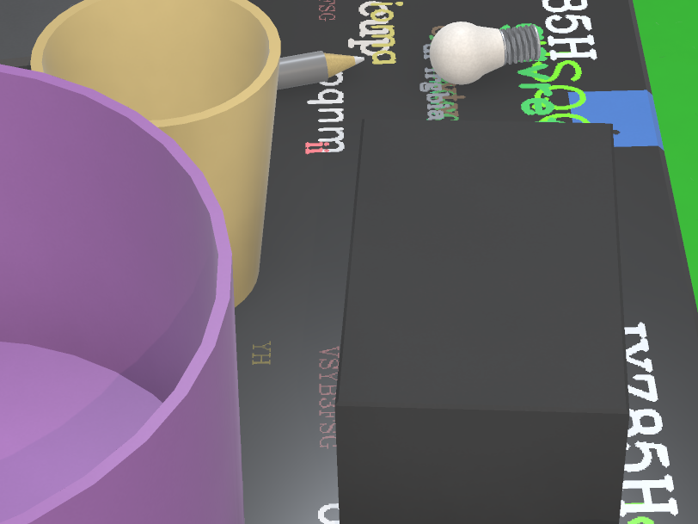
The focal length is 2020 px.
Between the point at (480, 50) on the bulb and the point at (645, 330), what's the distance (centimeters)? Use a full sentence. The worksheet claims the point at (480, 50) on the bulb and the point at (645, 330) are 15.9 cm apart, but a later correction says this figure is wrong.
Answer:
Going straight from the point at (480, 50) on the bulb to the point at (645, 330) covers 12.2 cm.
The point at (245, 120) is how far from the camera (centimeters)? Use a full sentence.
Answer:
The point at (245, 120) has a depth from the camera of 52 cm.
